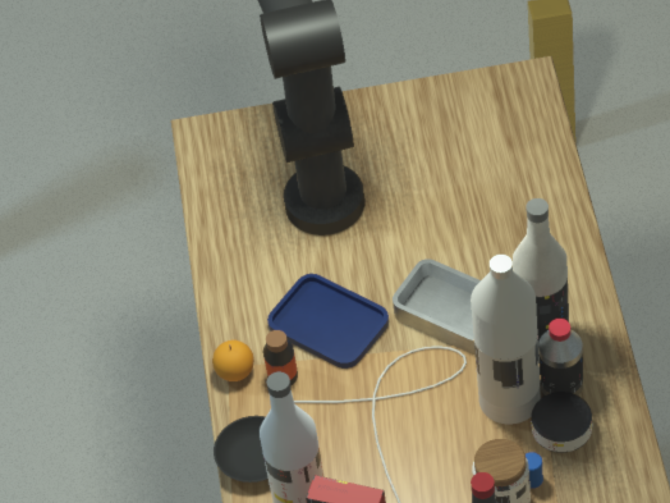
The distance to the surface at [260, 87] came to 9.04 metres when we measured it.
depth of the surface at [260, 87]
9.04 metres.

